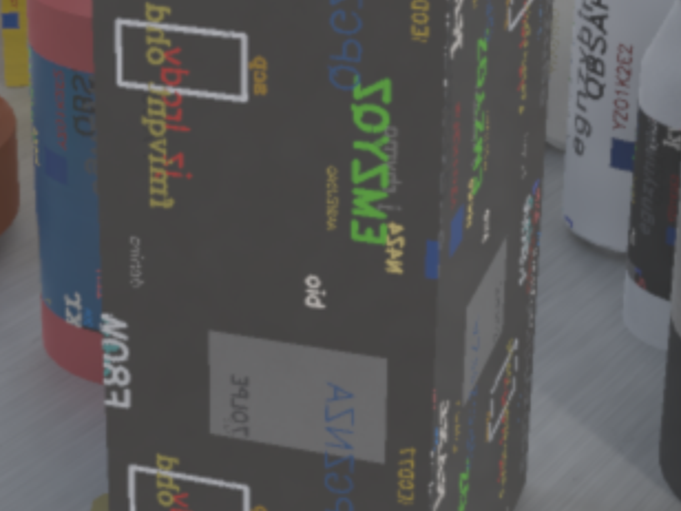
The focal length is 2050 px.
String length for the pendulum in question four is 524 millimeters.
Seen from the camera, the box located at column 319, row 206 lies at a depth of 368 millimeters.
